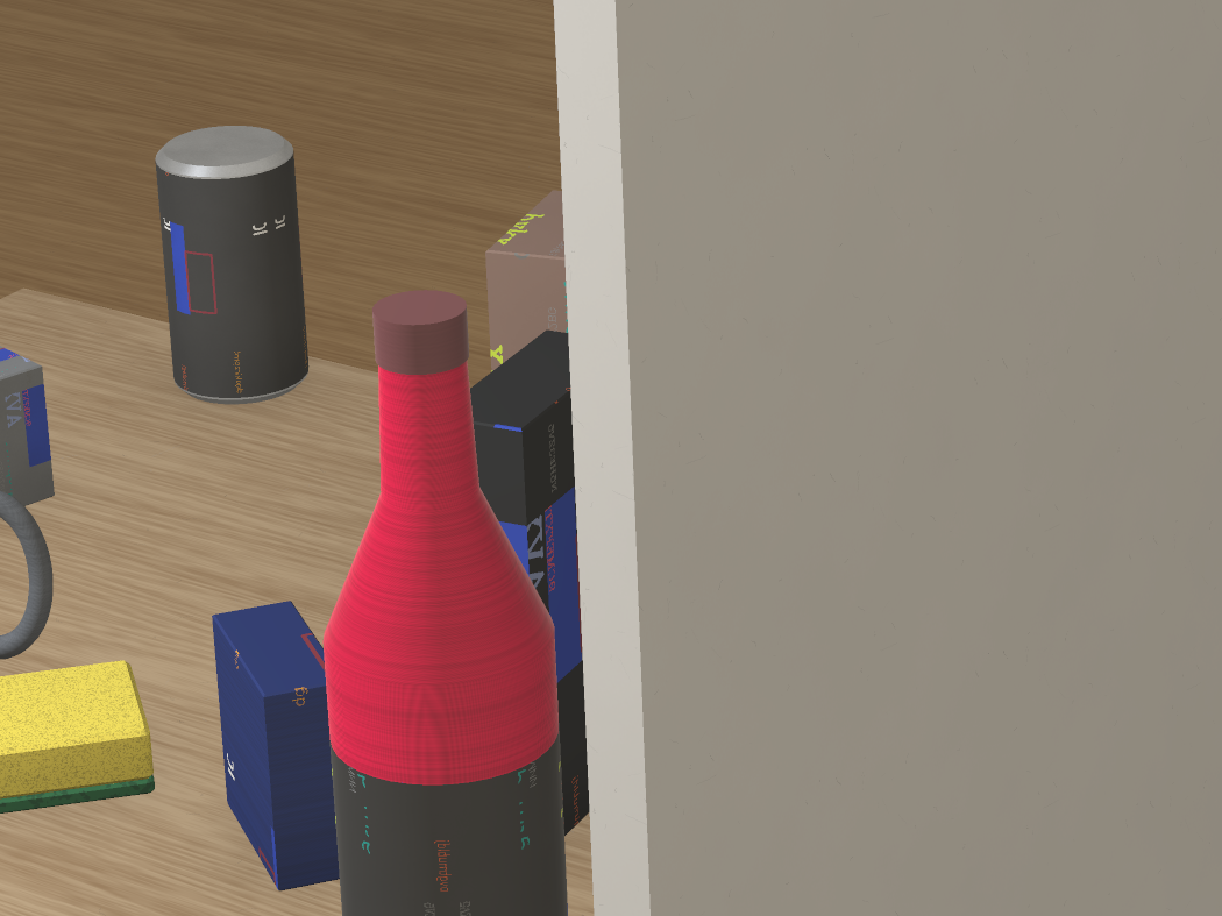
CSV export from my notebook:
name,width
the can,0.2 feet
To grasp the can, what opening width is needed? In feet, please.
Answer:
0.2
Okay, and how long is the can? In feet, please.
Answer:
0.4
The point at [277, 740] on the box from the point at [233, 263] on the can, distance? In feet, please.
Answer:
1.5
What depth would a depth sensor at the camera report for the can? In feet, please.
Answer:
6.3
